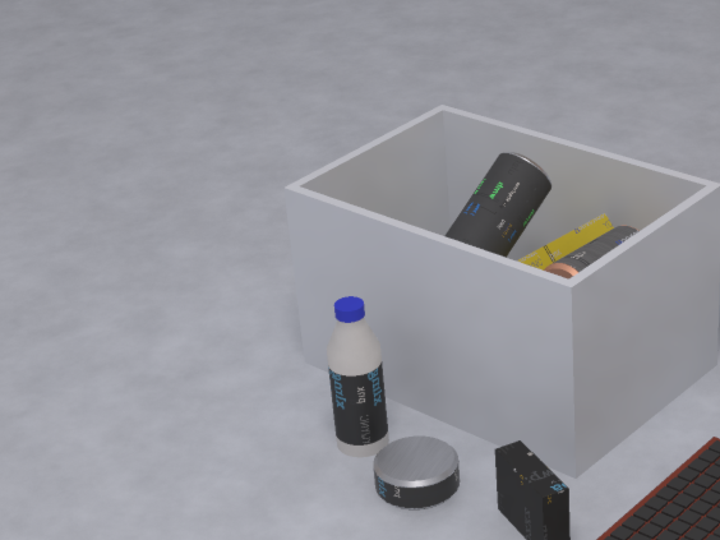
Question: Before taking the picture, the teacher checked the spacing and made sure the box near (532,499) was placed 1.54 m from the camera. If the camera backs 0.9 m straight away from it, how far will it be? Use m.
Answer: 2.44 m

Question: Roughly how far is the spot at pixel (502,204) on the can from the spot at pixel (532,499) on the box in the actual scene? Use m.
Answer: 0.34 m

